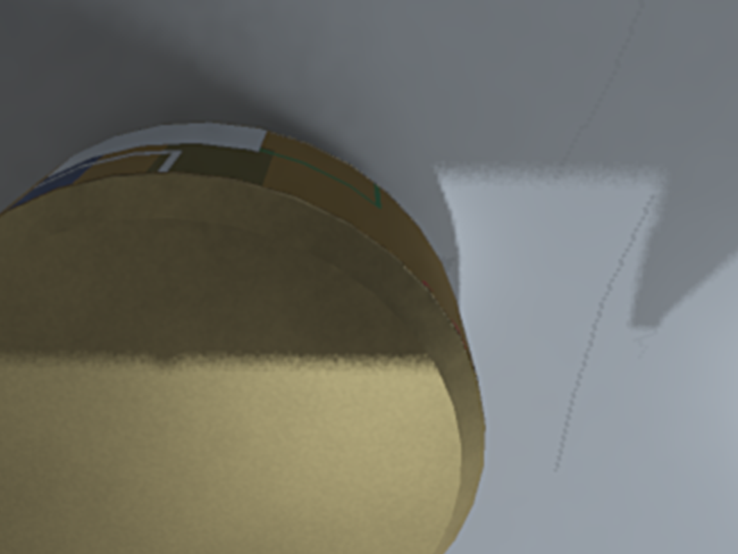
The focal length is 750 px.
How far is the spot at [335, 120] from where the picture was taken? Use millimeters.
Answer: 119
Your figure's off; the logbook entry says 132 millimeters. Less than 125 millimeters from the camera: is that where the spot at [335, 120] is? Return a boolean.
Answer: False
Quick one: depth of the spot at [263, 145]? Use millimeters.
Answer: 119
